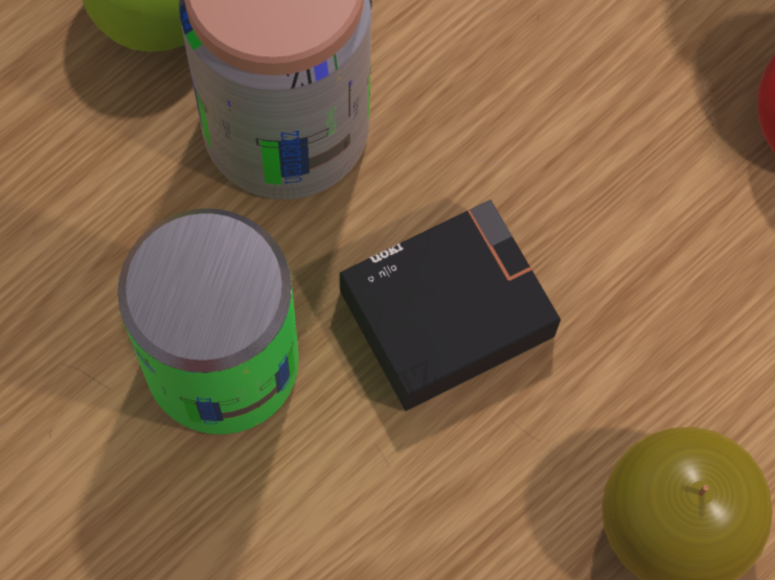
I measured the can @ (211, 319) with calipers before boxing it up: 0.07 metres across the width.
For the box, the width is 0.085 metres.
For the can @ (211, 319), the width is 0.07 metres.
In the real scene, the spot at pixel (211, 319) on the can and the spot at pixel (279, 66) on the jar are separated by 0.11 metres, point to point.
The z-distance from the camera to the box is 0.818 metres.
